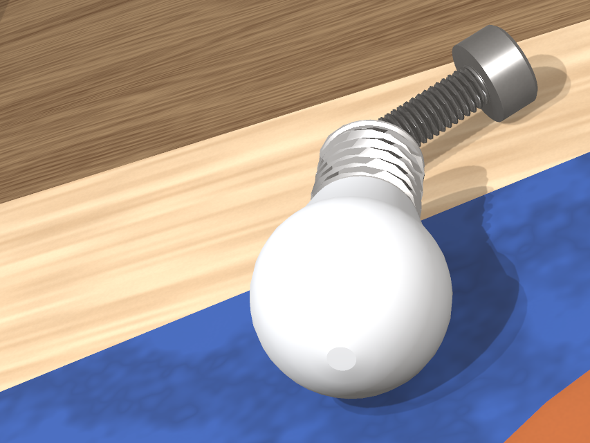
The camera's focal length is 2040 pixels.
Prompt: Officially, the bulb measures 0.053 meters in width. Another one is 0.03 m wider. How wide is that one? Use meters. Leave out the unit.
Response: 0.083

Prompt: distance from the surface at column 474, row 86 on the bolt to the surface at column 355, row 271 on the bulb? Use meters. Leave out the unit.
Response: 0.145

